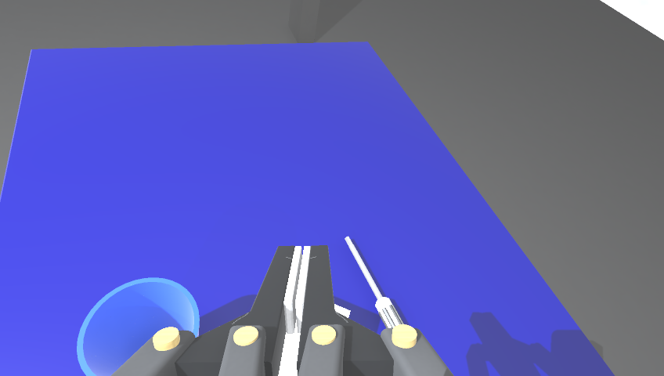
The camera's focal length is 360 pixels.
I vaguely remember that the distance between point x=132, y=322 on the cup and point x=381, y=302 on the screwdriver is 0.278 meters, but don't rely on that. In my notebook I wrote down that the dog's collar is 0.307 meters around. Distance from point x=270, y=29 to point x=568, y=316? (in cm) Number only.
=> 237.9
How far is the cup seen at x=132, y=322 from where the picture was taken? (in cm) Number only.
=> 25
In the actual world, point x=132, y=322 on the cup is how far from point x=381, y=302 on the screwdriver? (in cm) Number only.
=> 20
